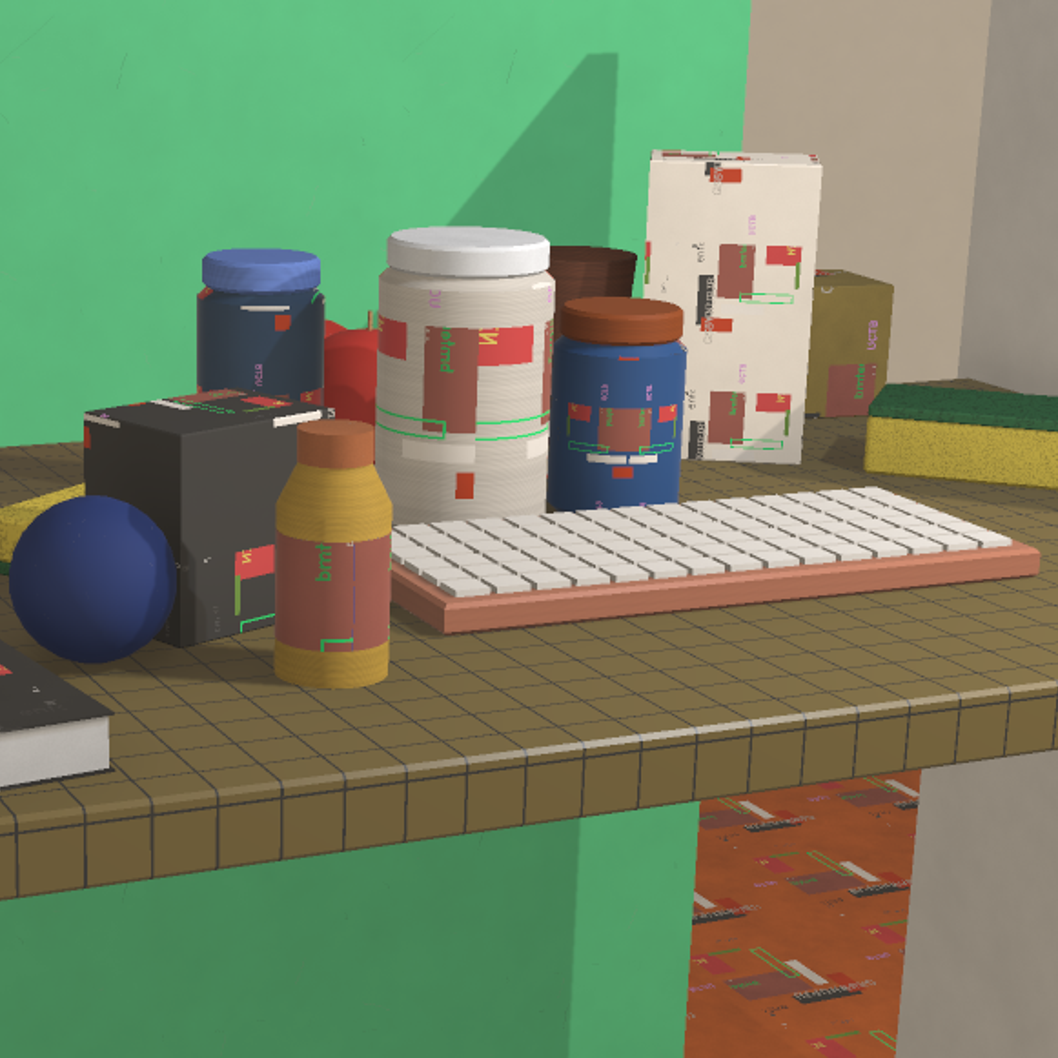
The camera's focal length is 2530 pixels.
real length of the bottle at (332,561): 104 mm
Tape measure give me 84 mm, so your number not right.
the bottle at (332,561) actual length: 84 mm
